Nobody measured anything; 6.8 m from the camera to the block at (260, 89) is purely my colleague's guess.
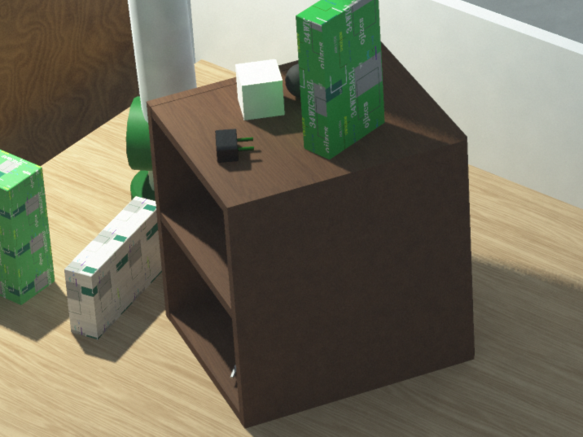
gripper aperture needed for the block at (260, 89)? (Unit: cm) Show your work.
Depth ≈ 387.6 cm
Opposite edges: (238, 92), (281, 86)
Span in pixels = √((281 − 238)² + (92 − 86)²) = 43 px
Focal length ≈ 3430 px
Physical span = depth × span in pixels ÷ focal length = 387.6 × 43 ÷ 3430 = 4.9 cm
